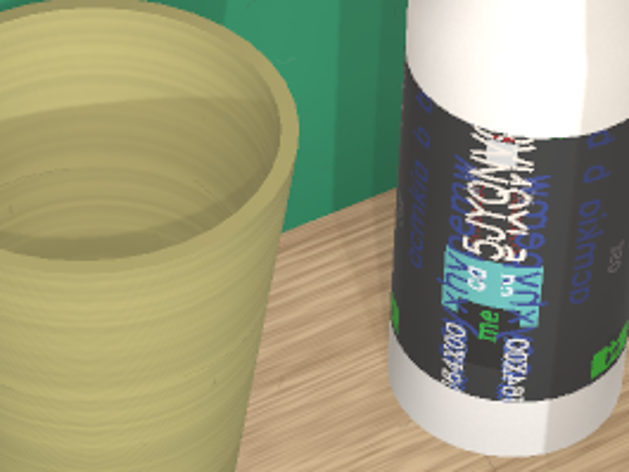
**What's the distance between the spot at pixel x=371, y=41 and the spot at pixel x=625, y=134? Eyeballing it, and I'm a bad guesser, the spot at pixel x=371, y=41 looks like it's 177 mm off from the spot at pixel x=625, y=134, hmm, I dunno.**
85 mm

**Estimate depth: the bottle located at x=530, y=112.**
473 mm

